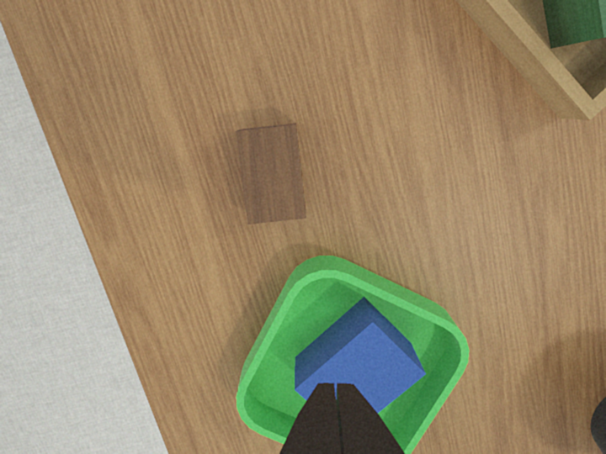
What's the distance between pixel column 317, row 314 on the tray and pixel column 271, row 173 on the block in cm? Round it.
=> 9cm or so.
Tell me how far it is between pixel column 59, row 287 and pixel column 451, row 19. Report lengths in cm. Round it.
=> The distance is about 96cm.
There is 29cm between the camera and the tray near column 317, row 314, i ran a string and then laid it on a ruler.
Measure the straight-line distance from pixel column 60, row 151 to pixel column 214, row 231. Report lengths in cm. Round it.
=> 10cm
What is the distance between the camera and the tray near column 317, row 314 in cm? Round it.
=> The answer is 29cm.
